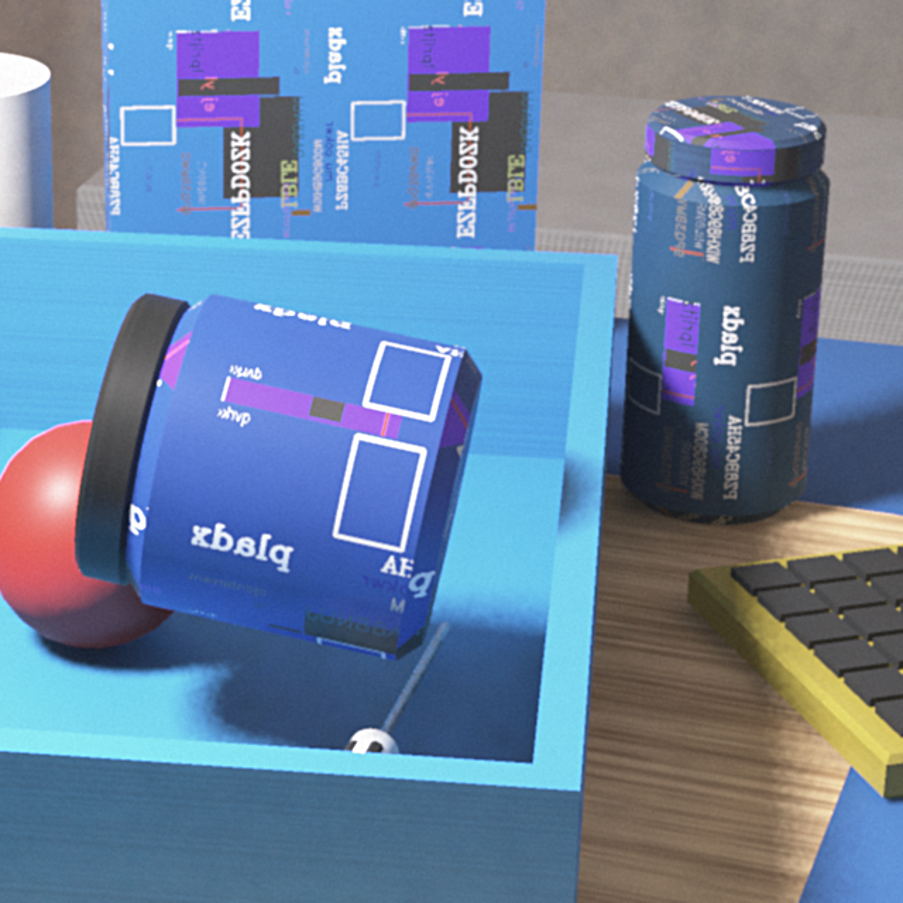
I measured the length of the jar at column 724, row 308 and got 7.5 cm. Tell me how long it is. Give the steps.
Actual span = 7.5 cm (given)
Answer: 7.5 cm
